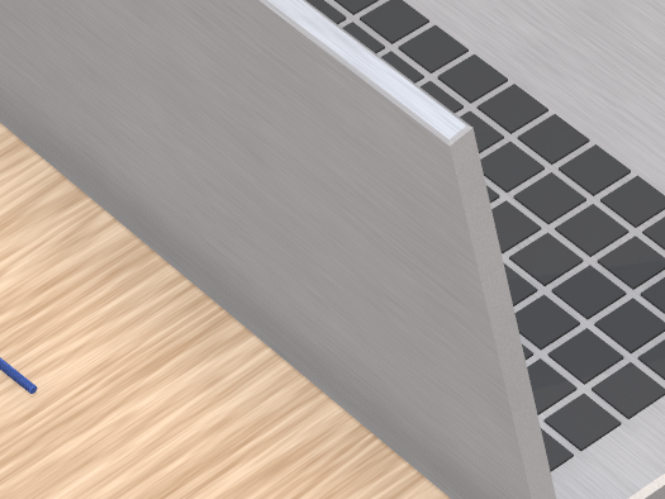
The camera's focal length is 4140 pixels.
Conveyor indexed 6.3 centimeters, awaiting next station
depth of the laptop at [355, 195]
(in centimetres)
about 110.7 centimeters
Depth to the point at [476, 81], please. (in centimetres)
about 131.8 centimeters
